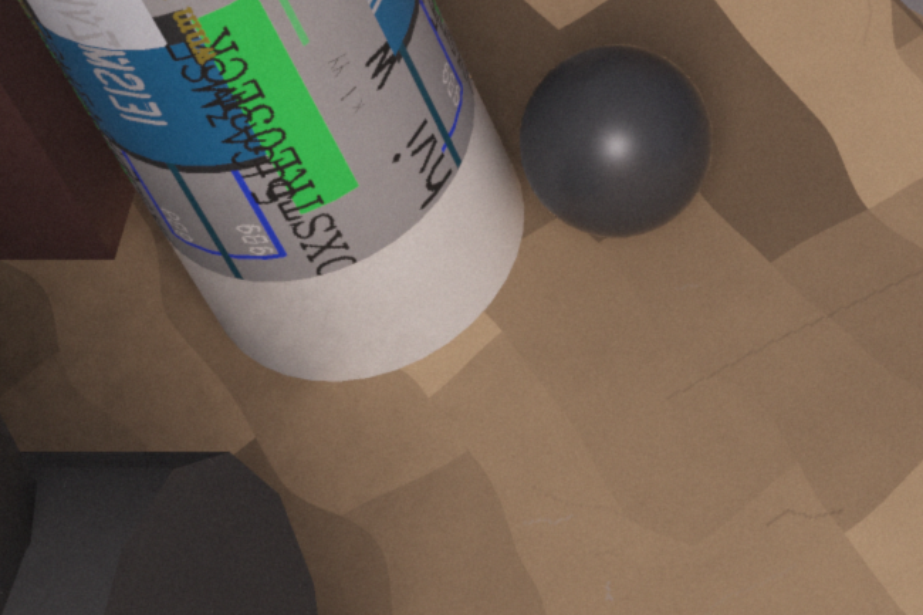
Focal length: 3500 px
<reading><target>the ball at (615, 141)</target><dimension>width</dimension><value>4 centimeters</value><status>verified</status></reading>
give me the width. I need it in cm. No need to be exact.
4 centimeters
